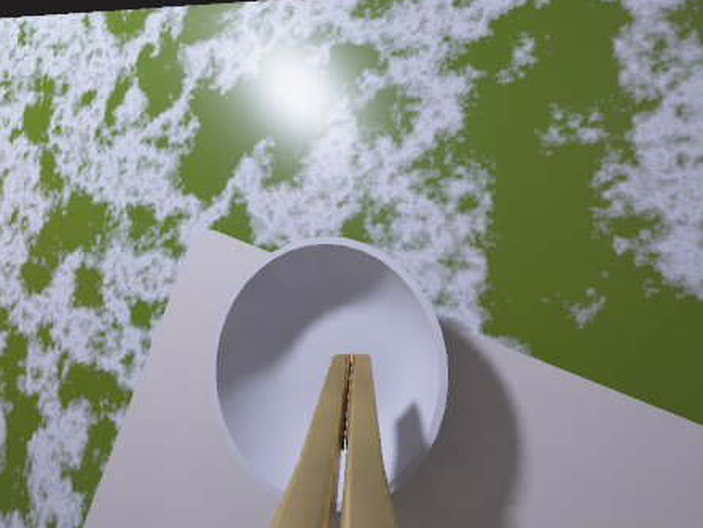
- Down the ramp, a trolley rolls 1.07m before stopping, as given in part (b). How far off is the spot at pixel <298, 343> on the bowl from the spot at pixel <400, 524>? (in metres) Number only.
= 0.09
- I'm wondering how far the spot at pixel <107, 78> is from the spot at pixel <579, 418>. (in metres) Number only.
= 0.34
